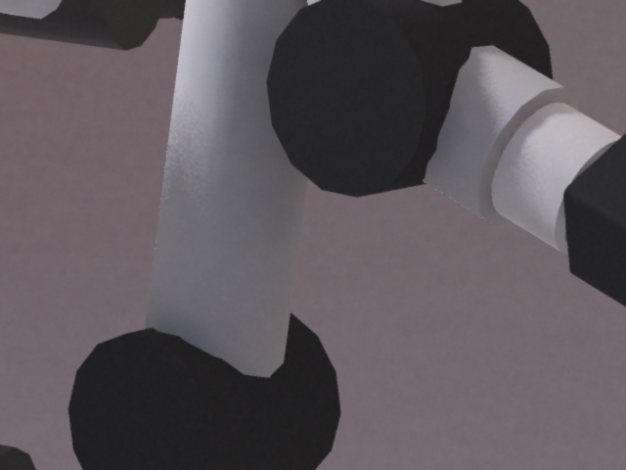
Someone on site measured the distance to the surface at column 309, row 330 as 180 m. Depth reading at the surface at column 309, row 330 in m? That 180 m doesn't fit this picture. I'd estimate 1.76 m.
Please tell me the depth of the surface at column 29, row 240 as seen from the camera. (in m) about 2.99 m
